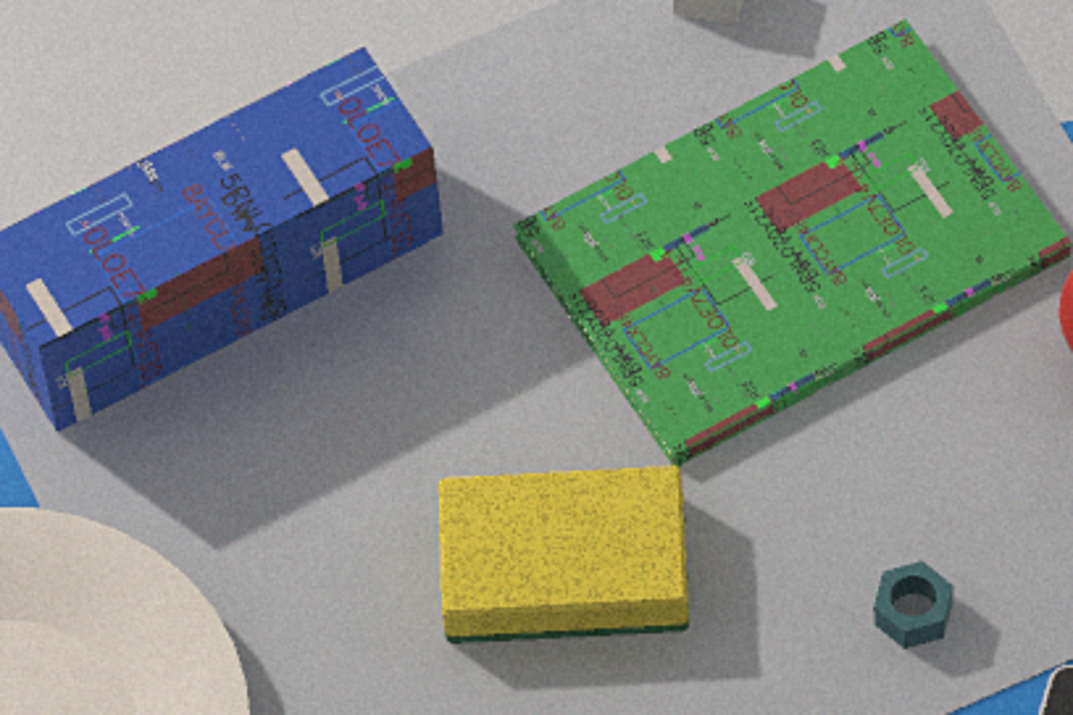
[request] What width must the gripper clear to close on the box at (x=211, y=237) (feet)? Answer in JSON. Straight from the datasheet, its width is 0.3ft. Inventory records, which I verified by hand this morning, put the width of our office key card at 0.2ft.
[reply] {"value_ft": 0.3}
